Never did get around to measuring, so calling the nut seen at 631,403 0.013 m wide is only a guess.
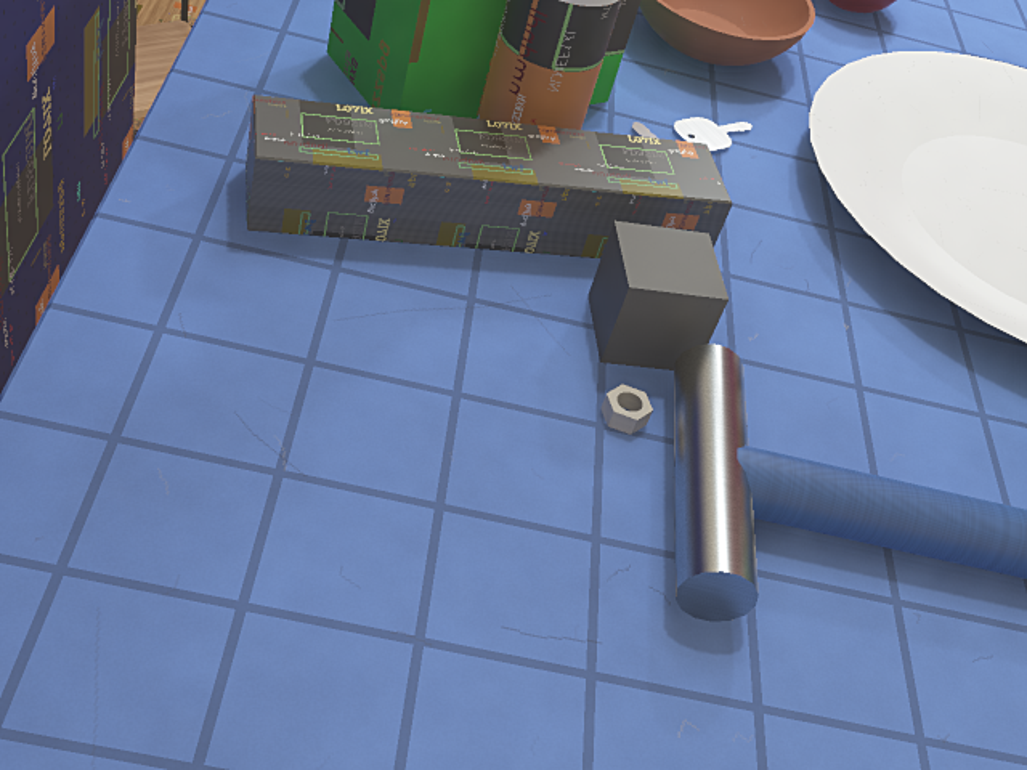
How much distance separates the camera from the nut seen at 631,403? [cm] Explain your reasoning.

Physical span ≈ 1.8 cm
Edge pixels: (604, 400), (648, 418)
Span in the image = √((648 − 604)² + (418 − 400)²) = 48 px
Focal length ≈ 1290 px
Depth = focal length × physical span ÷ span in the image = 1290 × 1.8 ÷ 48 = 48.4 cm
